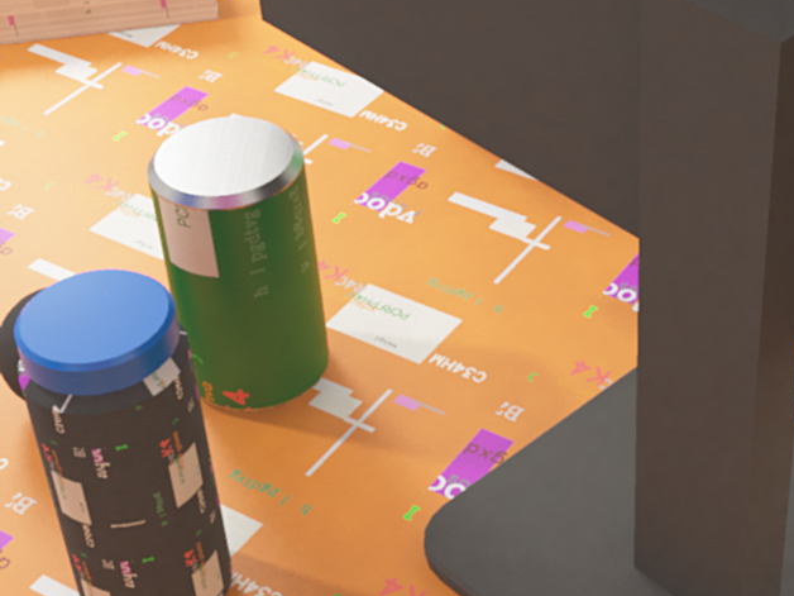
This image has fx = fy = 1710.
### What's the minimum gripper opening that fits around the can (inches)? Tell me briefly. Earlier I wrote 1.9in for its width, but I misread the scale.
Maybe 2.5in.

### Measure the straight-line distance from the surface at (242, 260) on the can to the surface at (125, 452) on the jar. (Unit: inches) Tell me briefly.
Roughly 5.2in in a straight line.

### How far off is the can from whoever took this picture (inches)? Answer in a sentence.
I'd estimate 28.4in.

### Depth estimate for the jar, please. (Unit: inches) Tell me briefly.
About 23.9in.

